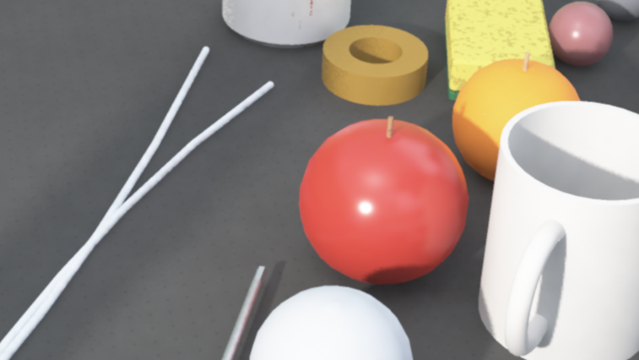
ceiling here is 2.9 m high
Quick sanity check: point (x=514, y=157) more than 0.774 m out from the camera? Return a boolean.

False

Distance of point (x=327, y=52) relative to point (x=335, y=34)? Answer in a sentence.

From point (x=335, y=34) to point (x=327, y=52) it is 0.024 m.

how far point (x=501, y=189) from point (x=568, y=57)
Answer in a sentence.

Measured in 3D, the distance from point (x=501, y=189) to point (x=568, y=57) is 0.254 m.

